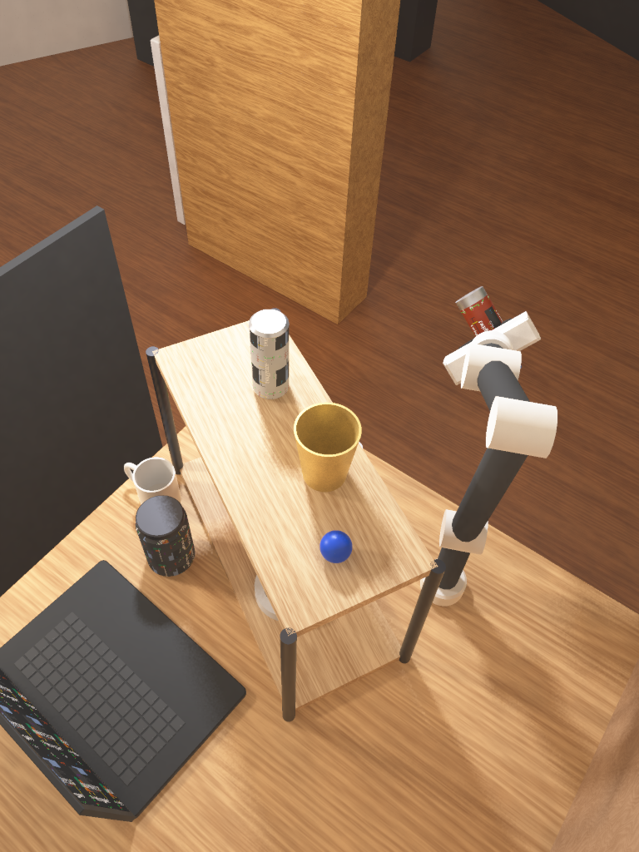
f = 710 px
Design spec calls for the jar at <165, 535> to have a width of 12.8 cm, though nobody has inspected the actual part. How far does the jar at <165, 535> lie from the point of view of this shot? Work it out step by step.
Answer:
Real size: about 7.6 cm
Opposite edges: (141, 543), (189, 527)
Size in the image = sqrt((189 - 141)^2 + (543 - 527)^2) = 51 px
Depth = focal length * real size / size in the image = 710 * 7.6 / 51 = 105.8 cm
